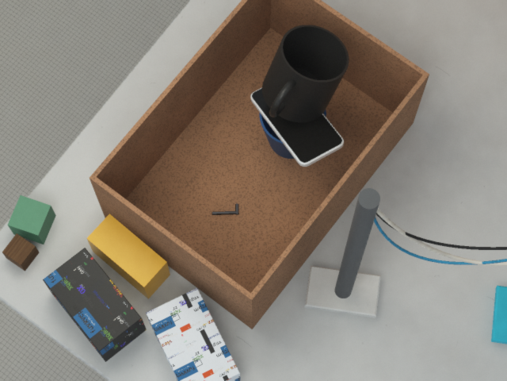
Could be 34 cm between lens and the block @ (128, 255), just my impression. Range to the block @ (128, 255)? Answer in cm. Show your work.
Physical span ≈ 11.7 cm
Opposite edges: (96, 228), (161, 283)
Span in the image = √((161 − 96)² + (283 − 228)²) = 85 px
Focal length ≈ 1200 px
Depth = focal length × physical span / span in the image = 1200 × 11.7 / 85 = 165.2 cm
